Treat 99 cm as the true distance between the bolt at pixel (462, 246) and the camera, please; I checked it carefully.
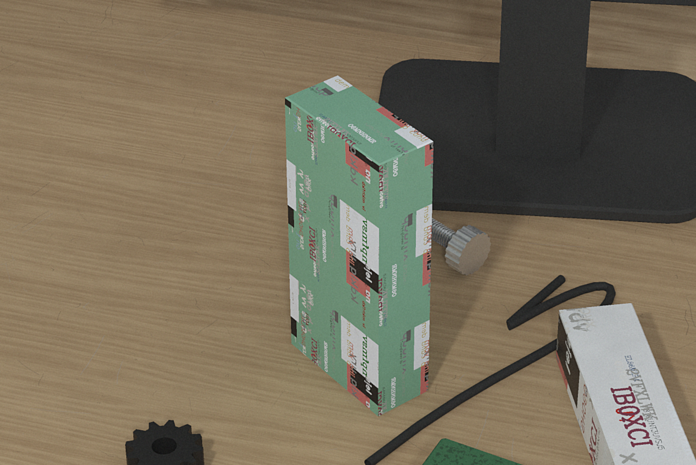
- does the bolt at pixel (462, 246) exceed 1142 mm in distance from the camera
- Nope.
